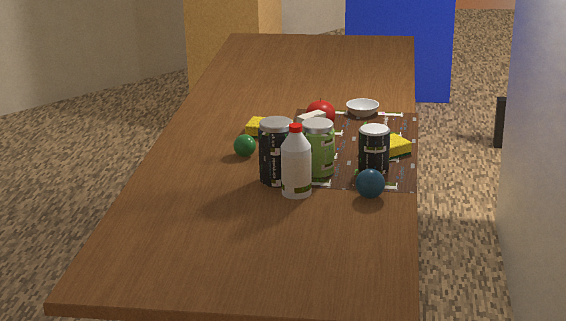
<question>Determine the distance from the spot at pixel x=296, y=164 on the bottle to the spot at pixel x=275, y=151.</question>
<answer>7cm</answer>
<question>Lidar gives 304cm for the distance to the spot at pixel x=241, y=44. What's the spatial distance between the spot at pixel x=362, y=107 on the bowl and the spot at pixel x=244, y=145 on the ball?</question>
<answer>46cm</answer>
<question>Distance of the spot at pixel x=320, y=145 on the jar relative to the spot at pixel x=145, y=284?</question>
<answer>57cm</answer>
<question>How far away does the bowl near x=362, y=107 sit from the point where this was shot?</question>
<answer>240cm</answer>
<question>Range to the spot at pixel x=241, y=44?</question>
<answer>304cm</answer>
